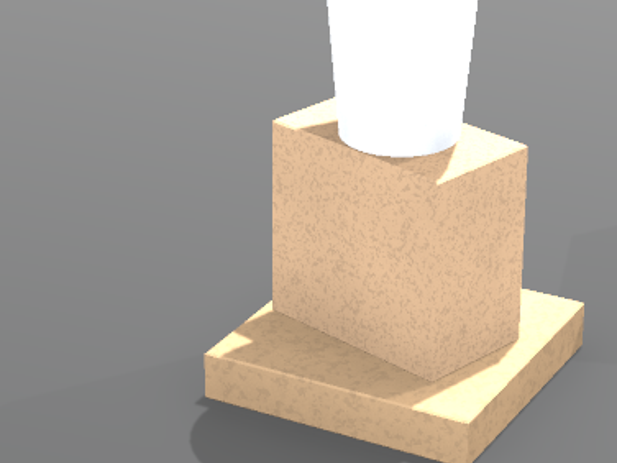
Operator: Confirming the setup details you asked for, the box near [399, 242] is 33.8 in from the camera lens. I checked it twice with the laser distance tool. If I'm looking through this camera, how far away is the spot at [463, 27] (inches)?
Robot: 33.1 in
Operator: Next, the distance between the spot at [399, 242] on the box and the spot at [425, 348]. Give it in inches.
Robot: 1.7 in
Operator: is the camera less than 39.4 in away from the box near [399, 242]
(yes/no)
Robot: yes
